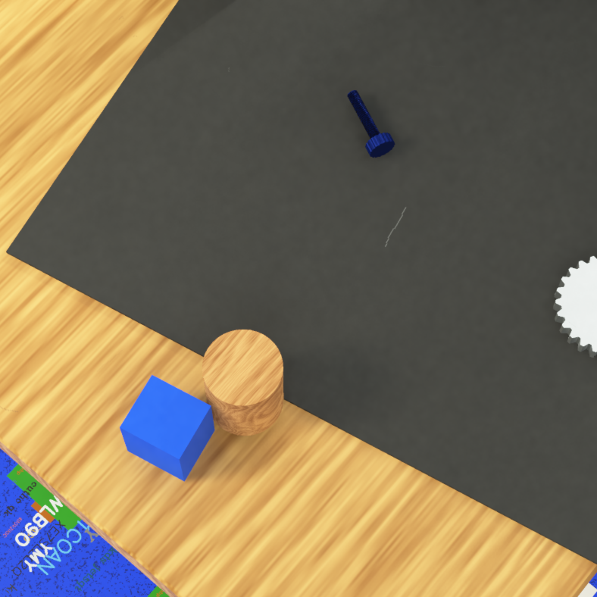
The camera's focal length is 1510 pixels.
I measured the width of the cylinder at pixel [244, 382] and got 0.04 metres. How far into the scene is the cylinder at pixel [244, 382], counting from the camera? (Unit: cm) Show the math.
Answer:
Real span = 4.0 cm (as stated)
Endpoints: (204, 382), (282, 382)
Span in the image = 282 − 204 = 78 px
Distance from the camera = focal length × real span / span in the image = 1510 × 4.0 / 78 = 77.4 cm
